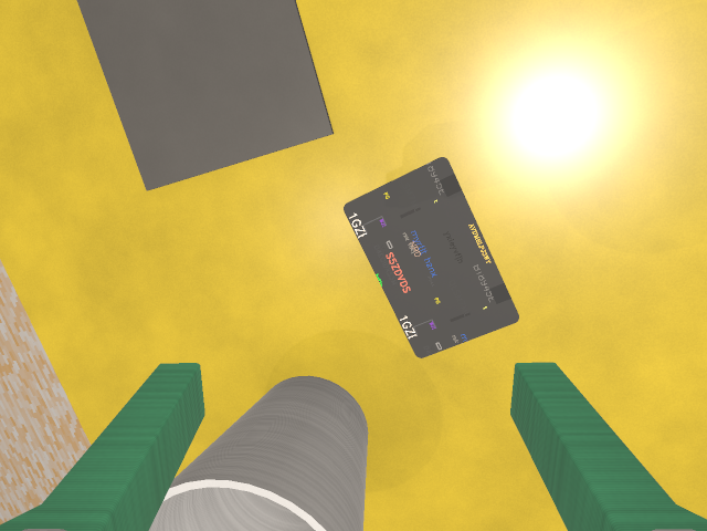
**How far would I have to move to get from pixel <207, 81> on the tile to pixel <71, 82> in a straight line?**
Approx. 7.4 cm.

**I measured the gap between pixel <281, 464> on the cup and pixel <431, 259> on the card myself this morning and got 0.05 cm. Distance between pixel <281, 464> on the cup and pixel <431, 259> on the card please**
Roughly 11.4 cm. The 0.05 cm figure must have the wrong number or unit.

